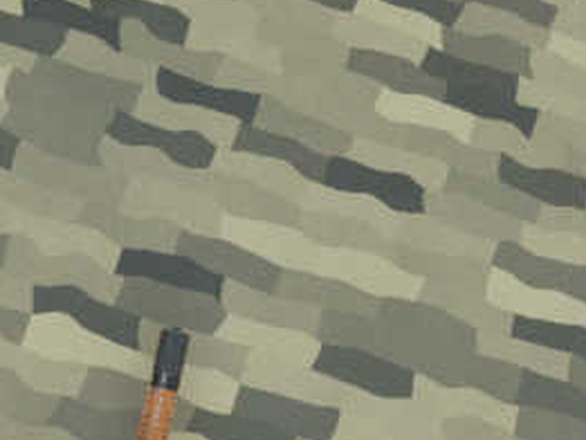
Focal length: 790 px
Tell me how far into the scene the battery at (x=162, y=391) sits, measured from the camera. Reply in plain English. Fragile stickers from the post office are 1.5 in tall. It's 10.5 in away.
